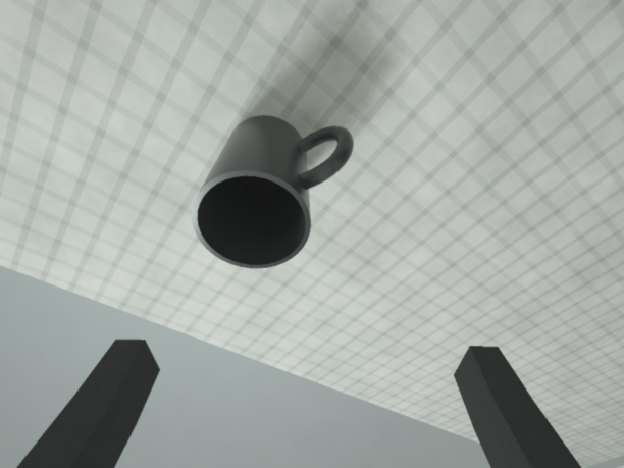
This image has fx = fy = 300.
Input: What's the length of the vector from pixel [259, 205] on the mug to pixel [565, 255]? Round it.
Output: around 0.34 m
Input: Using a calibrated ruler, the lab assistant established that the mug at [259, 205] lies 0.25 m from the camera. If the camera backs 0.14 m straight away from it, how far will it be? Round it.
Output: 0.39 m
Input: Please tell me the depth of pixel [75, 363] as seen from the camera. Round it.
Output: around 1.61 m
